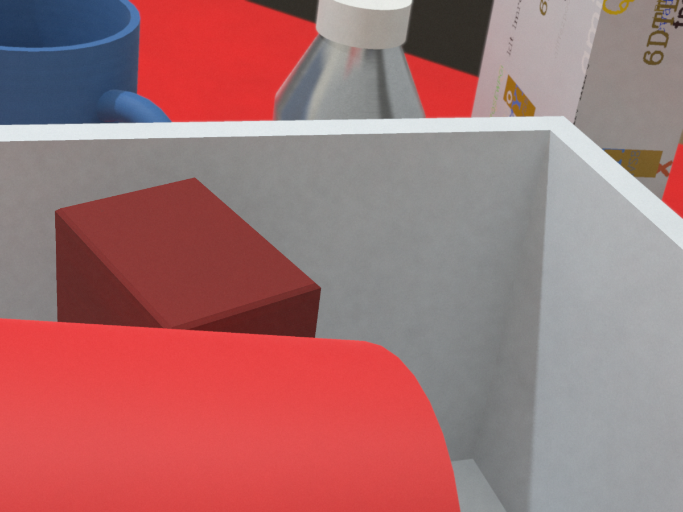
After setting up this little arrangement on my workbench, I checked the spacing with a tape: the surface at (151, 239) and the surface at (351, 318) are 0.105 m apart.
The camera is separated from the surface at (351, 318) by 0.33 m.
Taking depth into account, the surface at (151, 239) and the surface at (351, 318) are 0.105 m apart.
